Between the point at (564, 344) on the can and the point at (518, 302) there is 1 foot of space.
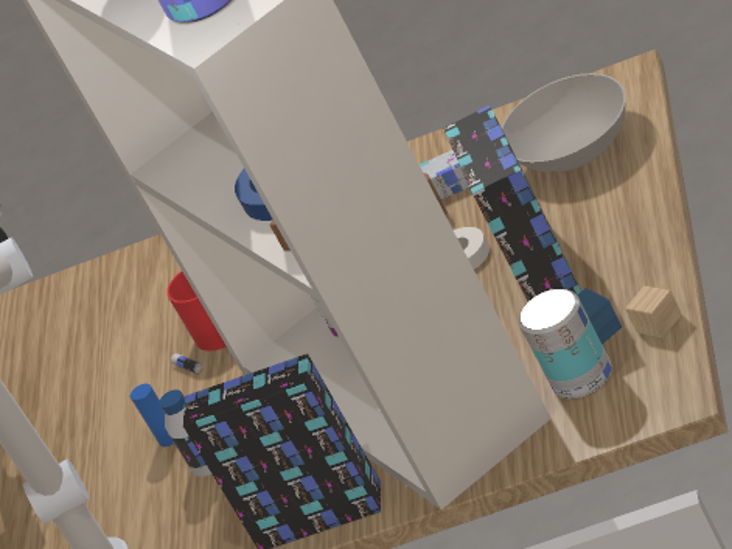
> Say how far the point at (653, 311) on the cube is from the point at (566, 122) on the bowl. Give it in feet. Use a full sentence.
The vector from the point at (653, 311) on the cube to the point at (566, 122) on the bowl has a length of 2 feet.
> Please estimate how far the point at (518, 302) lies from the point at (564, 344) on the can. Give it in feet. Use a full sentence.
A straight line from the point at (564, 344) on the can to the point at (518, 302) would be 1 foot long.
